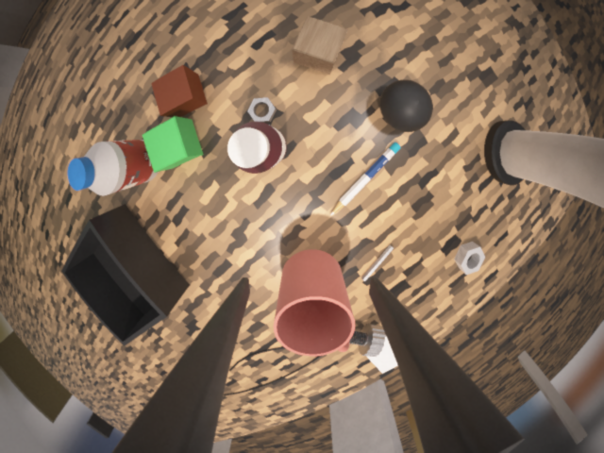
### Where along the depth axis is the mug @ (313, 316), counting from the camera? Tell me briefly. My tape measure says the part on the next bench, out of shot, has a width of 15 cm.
It's roughly 29 cm from the lens.

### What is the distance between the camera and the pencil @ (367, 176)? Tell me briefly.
The pencil @ (367, 176) sits about 26.5 cm away.

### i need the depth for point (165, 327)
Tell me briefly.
I'd estimate 35.3 cm.

